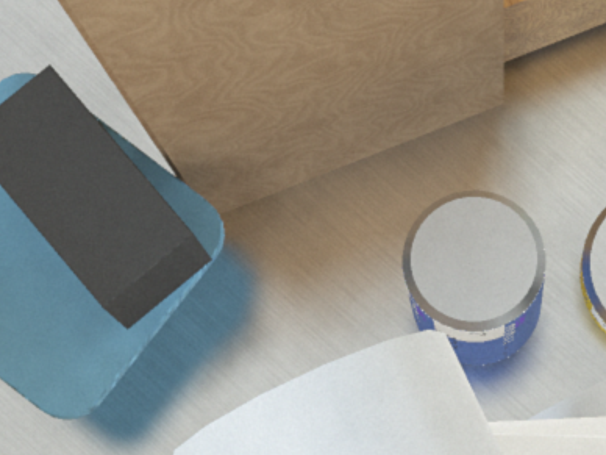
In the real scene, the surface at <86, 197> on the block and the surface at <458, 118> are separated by 22.8 cm, point to point.
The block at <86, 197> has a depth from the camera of 98 cm.
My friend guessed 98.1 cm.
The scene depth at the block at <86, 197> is 98 cm.
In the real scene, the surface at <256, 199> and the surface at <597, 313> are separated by 18.8 cm, point to point.
